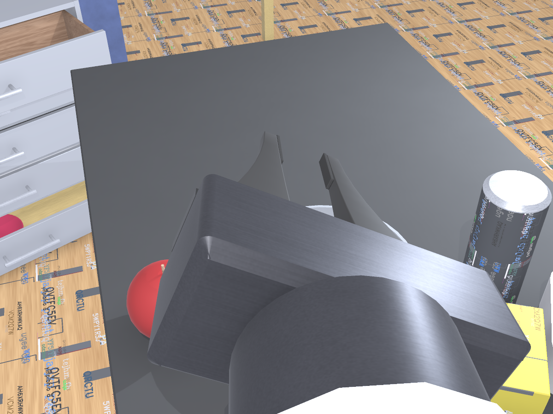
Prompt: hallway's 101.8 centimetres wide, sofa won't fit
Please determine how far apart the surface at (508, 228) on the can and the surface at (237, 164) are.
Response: Going straight from the surface at (508, 228) on the can to the surface at (237, 164) covers 35.1 centimetres.

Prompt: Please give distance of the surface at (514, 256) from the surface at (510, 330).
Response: The surface at (514, 256) and the surface at (510, 330) are 37.1 centimetres apart.

